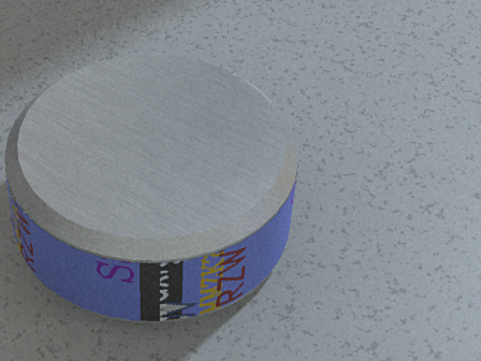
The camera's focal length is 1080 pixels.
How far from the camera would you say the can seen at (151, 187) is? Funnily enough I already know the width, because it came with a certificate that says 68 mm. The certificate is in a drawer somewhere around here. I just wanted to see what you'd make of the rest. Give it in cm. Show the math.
Real size = 6.8 cm (as stated)
Endpoints: (8, 189), (294, 189)
Apparent size = 294 - 8 = 286 px
Depth = focal length * real size / apparent size = 1080 * 6.8 / 286 = 25.7 cm
